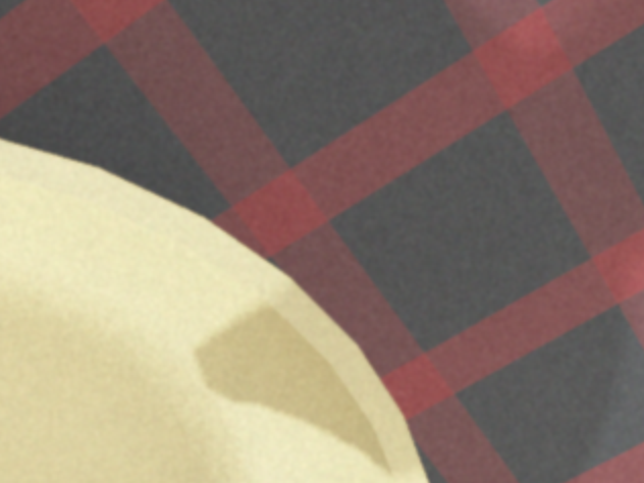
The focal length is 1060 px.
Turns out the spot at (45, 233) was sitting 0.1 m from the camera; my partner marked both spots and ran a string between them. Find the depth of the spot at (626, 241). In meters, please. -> 0.12
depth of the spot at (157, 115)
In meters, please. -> 0.106
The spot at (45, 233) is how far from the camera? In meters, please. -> 0.1
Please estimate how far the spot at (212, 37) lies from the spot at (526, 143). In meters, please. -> 0.034
